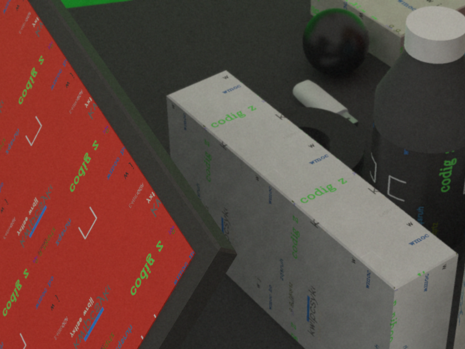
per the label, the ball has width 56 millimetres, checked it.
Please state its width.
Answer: 56 millimetres
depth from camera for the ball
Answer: Approx. 1064 millimetres
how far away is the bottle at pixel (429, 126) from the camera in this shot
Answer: Approx. 831 millimetres
